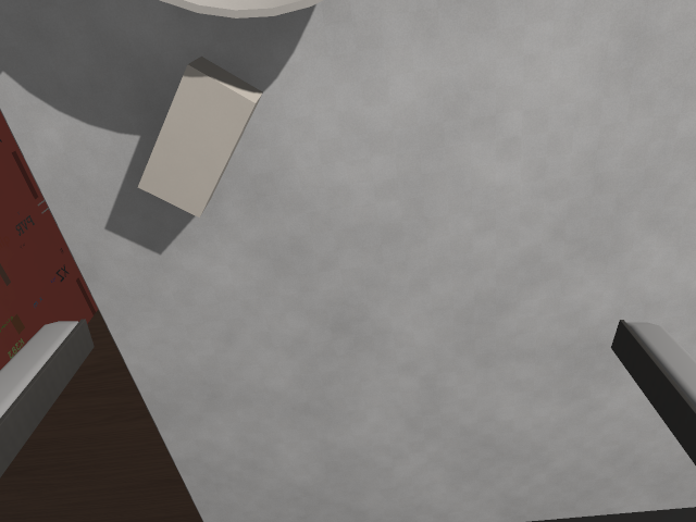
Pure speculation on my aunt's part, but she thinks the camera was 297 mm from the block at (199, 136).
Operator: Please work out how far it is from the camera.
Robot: 249 mm.
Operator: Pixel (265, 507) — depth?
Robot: 442 mm.
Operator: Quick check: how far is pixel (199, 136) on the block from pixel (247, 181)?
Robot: 45 mm.
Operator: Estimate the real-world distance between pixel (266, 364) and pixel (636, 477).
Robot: 329 mm.
